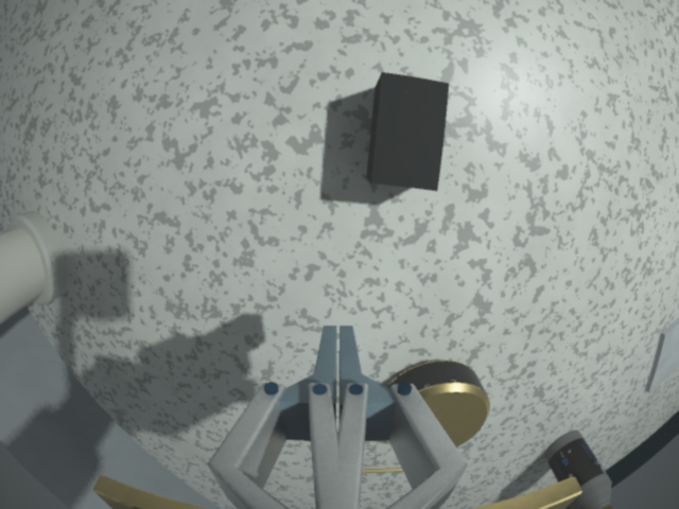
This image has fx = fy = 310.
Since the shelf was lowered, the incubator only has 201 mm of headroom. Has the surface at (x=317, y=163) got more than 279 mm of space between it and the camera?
no

